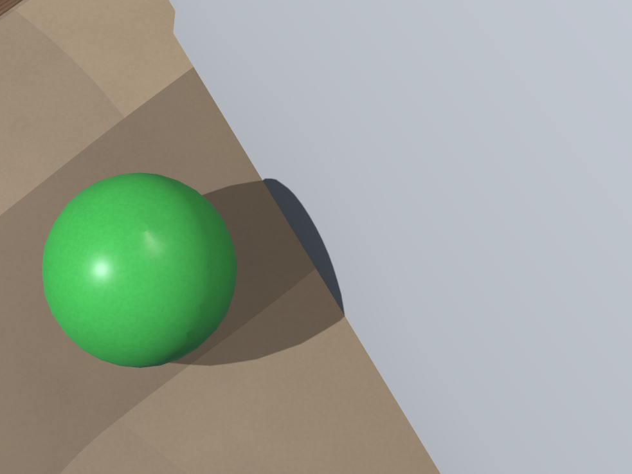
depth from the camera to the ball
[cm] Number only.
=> 39.4
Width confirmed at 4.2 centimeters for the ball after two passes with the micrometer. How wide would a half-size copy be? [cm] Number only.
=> 2.1
